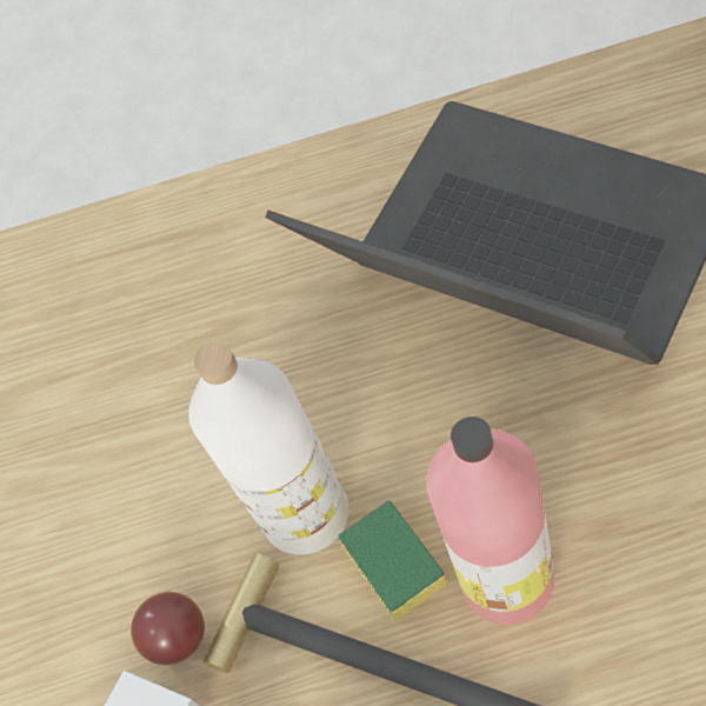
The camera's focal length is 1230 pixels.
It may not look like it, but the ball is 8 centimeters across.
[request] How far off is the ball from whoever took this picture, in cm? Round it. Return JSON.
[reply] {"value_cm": 137}
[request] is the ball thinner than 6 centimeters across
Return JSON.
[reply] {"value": false}
